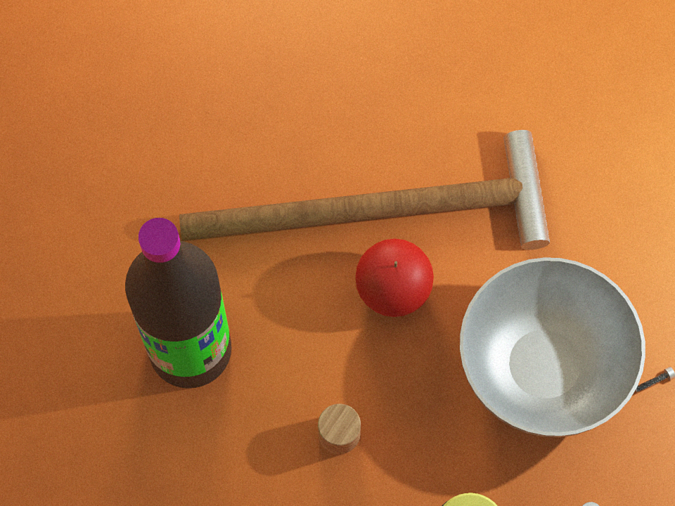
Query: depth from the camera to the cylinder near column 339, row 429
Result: approximately 1.54 m
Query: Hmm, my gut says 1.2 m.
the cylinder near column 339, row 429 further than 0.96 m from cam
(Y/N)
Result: Y
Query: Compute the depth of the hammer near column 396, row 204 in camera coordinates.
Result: approximately 1.62 m
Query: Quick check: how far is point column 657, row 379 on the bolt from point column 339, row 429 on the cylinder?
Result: approximately 0.29 m
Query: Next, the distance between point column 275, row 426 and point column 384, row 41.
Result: approximately 0.4 m
